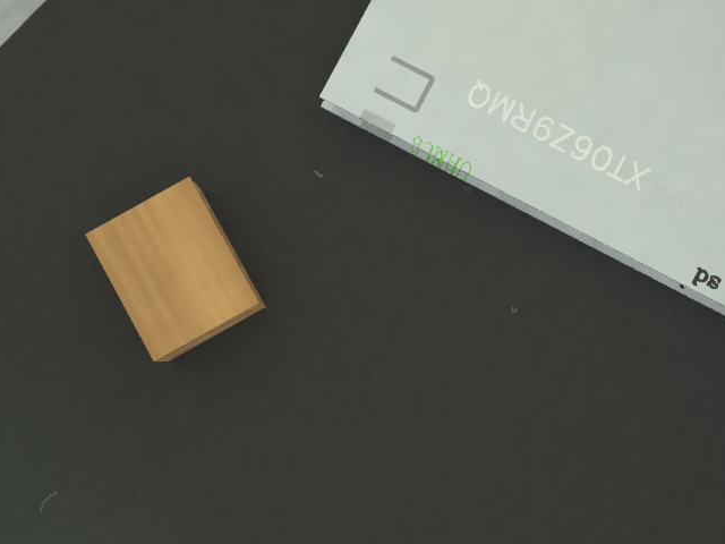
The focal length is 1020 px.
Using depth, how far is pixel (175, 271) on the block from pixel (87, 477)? 65 millimetres
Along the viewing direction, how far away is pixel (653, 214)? 276 millimetres
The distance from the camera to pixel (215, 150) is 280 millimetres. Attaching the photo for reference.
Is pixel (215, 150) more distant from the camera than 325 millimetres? no
